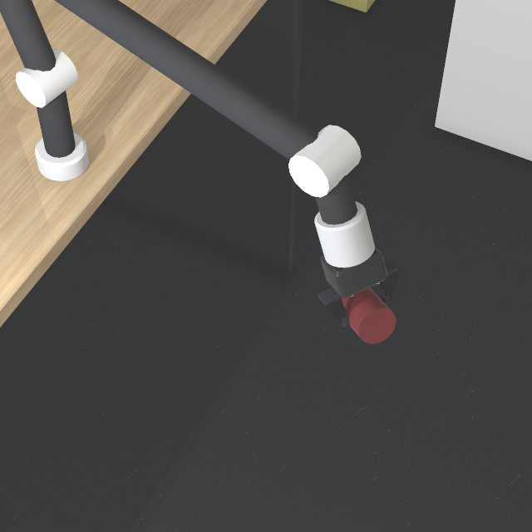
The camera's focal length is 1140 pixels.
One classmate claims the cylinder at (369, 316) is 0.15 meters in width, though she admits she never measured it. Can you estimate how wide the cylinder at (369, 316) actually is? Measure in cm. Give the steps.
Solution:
Distance from the camera ≈ 133.7 cm
Opposite edges: (353, 297), (386, 337)
Size in the image = √((386 − 353)² + (337 − 297)²) = 52 px
Actual size = distance from the camera × size in the image ÷ focal length = 133.7 × 52 ÷ 1140 = 6.1 cm
